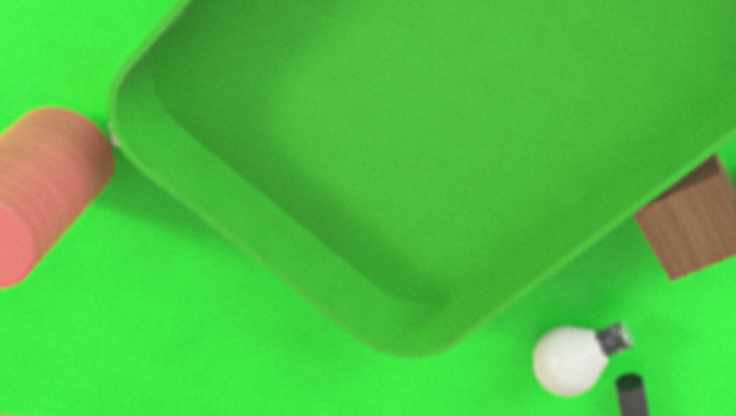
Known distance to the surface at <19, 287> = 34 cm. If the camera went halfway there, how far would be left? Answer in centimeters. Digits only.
17
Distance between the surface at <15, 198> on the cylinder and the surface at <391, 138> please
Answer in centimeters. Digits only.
10.5
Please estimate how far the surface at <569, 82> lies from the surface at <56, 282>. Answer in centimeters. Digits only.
19.3
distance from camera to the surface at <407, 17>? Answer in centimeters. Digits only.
25.9
